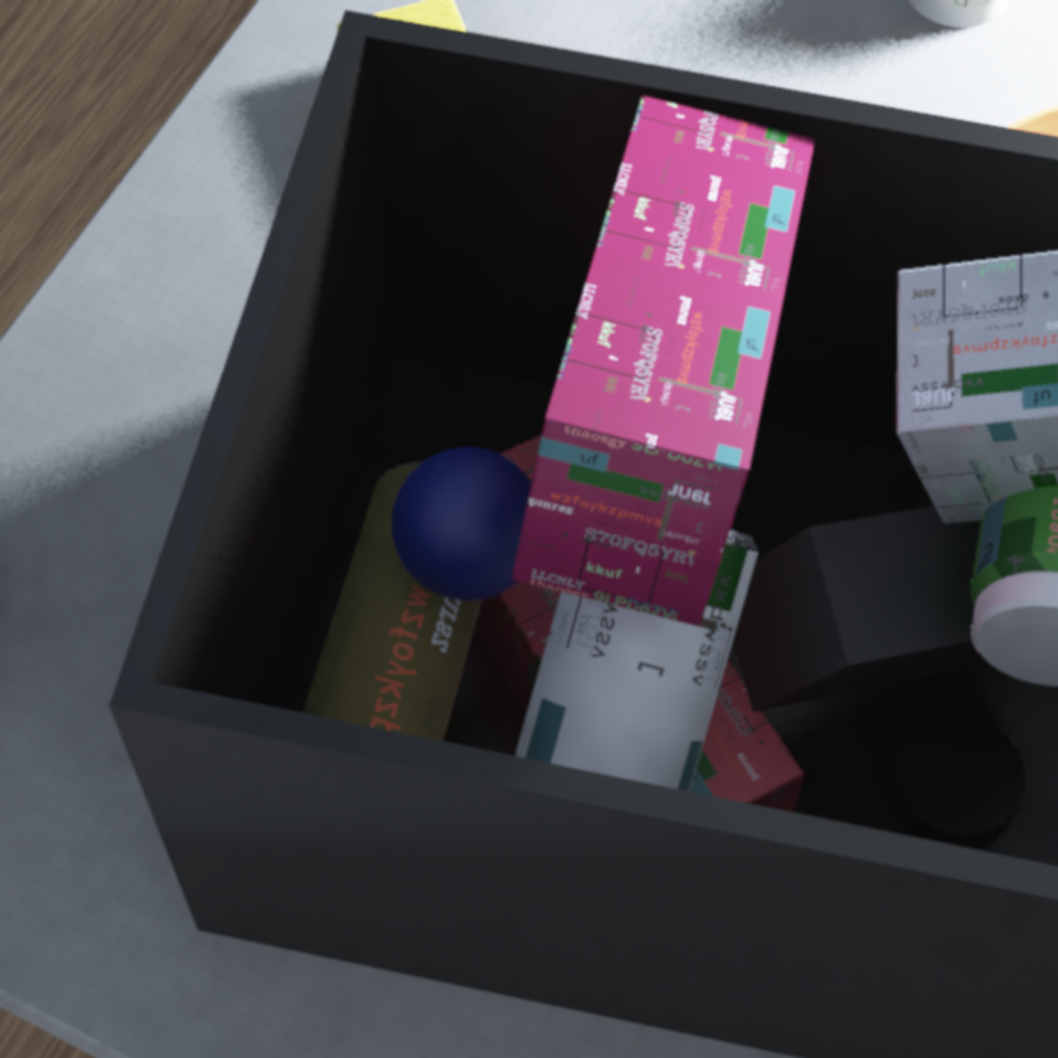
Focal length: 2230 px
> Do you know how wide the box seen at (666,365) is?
approximately 2.6 inches
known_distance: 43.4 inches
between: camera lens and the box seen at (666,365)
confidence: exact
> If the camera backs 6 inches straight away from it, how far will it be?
49.4 inches
